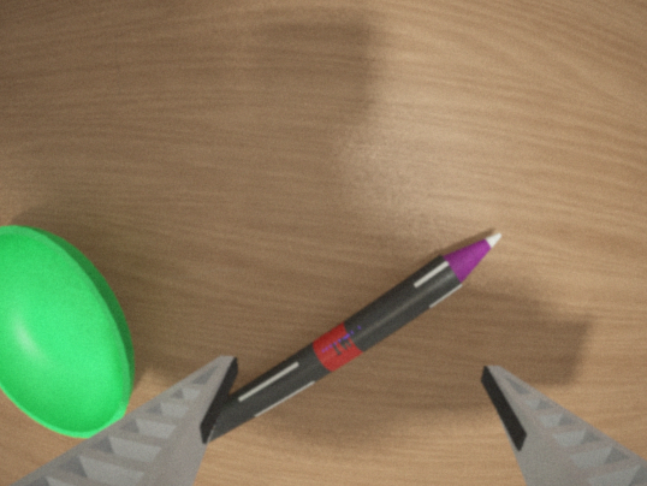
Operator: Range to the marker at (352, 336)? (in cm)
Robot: roughly 12.7 cm
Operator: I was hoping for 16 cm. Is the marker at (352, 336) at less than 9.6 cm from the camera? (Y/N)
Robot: N
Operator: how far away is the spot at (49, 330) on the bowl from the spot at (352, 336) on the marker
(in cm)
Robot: roughly 13.5 cm
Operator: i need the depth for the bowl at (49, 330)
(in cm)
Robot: roughly 14.6 cm
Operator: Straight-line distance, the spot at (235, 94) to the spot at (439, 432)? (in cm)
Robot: roughly 15.4 cm
